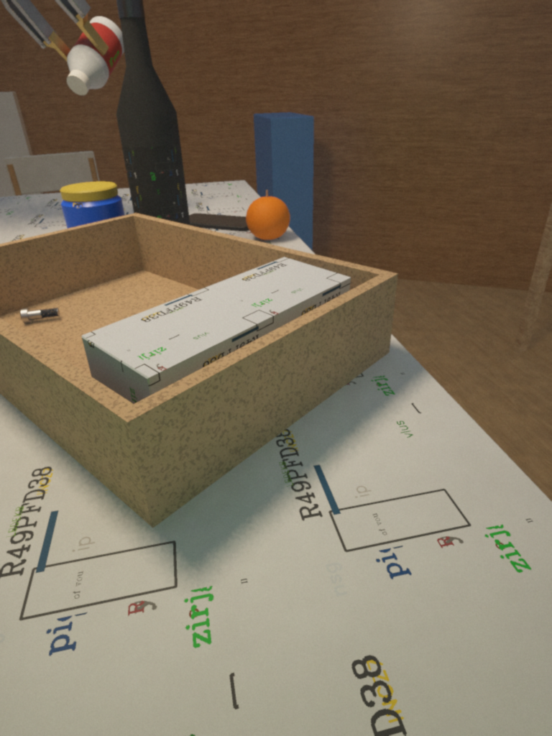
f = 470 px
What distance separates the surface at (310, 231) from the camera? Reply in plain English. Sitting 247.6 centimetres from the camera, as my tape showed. The answer is 247.6 centimetres.
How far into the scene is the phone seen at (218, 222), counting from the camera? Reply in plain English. That's 82.8 centimetres.
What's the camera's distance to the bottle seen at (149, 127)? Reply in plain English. The depth is 57.9 centimetres.
